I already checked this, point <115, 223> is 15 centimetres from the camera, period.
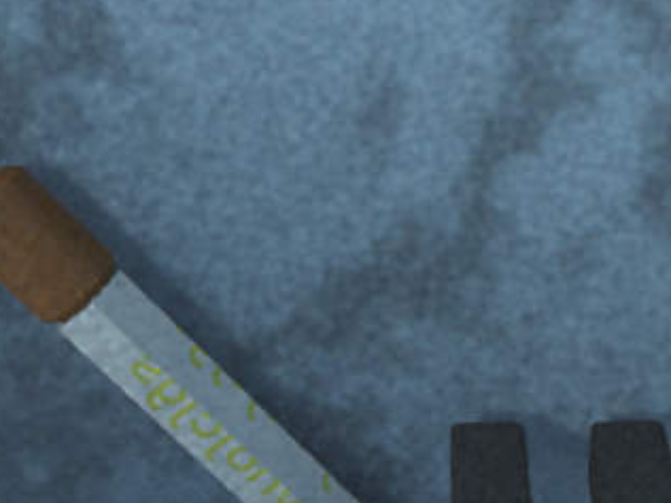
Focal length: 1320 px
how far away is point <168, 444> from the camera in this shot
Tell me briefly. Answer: The depth is 16.3 centimetres.
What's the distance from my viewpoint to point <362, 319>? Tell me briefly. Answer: 15.3 centimetres.
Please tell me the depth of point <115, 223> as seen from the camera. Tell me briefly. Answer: The camera is 15 centimetres from point <115, 223>.
